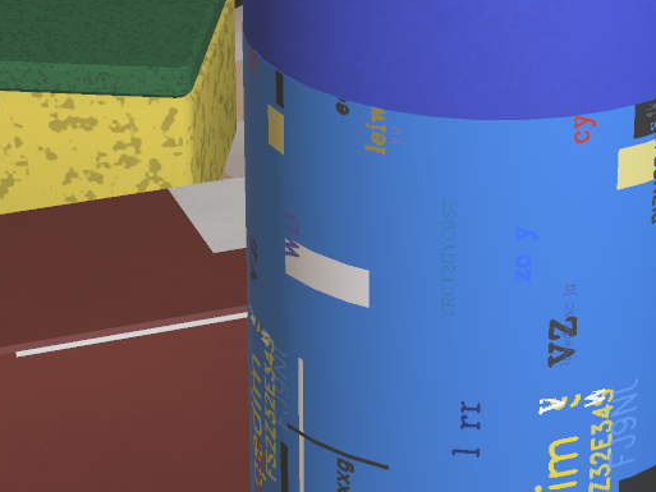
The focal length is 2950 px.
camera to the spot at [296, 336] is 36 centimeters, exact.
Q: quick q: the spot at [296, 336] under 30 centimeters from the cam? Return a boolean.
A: false
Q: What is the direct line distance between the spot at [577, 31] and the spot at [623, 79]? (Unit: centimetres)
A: about 1 centimeter
